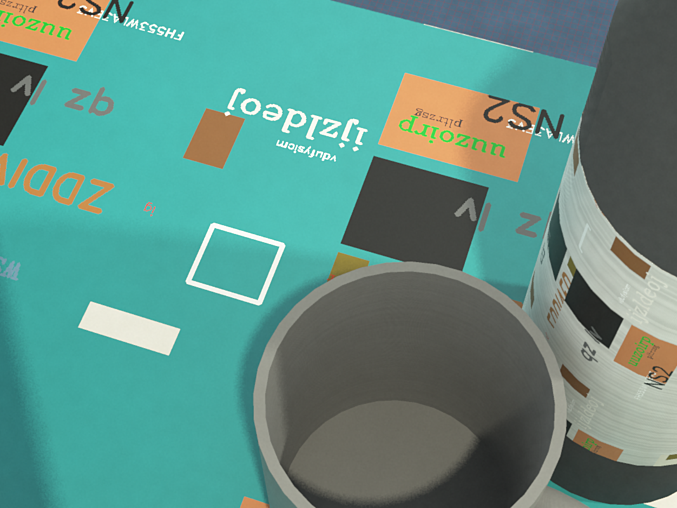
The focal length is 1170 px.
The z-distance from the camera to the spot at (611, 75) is 240mm.
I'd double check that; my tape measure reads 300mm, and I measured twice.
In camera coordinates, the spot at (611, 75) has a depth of 300mm.
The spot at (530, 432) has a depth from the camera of 417mm.
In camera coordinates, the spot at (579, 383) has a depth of 403mm.
